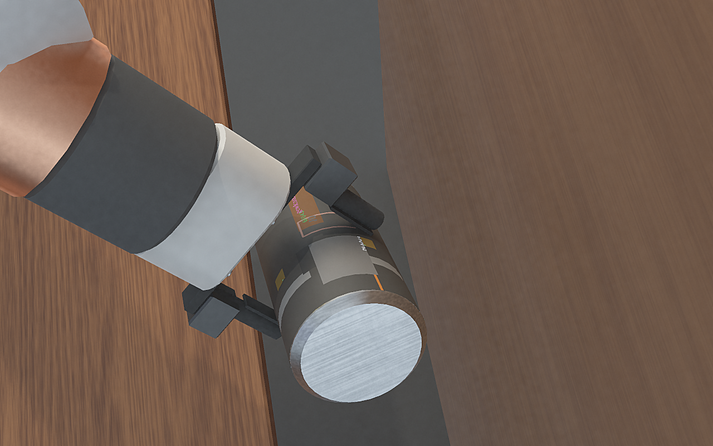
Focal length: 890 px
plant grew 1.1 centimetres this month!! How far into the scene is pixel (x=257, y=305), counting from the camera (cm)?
45.9 centimetres
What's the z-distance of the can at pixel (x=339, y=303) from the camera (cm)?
39.7 centimetres
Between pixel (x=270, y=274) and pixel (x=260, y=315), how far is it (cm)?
2.4 centimetres
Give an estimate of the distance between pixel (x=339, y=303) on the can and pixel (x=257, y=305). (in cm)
7.6 centimetres
